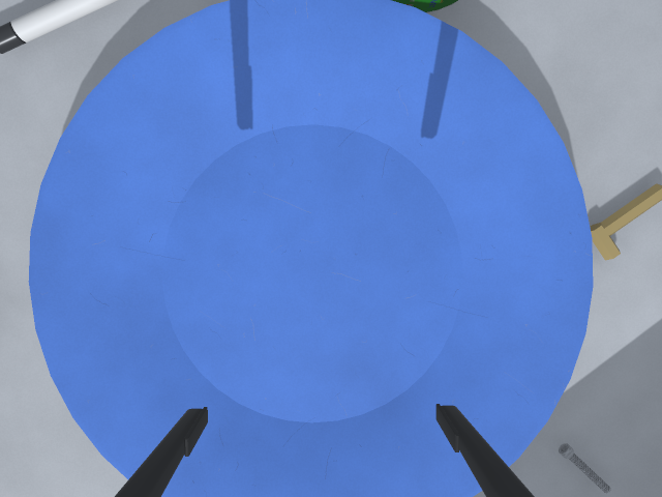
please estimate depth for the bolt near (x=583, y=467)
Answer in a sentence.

The distance from the camera to the bolt near (x=583, y=467) is 9 in.

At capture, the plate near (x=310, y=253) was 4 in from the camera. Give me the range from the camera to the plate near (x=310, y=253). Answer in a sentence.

The range from the camera to the plate near (x=310, y=253) is 4 in.

